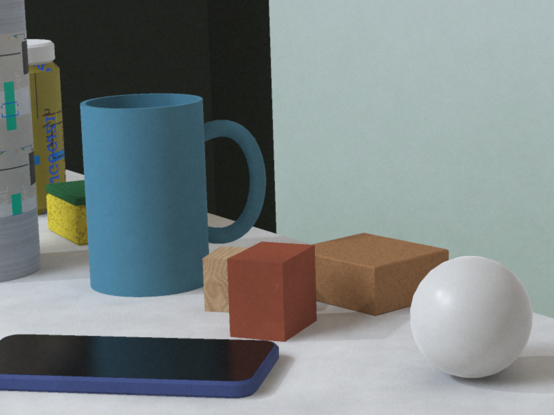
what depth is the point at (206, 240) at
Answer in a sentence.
Seen from the camera, the point at (206, 240) lies at a depth of 89.7 cm.
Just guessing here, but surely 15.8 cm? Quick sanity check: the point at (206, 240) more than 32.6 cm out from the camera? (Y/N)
Y
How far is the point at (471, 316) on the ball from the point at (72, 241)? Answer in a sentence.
The Euclidean distance from the point at (471, 316) on the ball to the point at (72, 241) measures 41.2 cm.
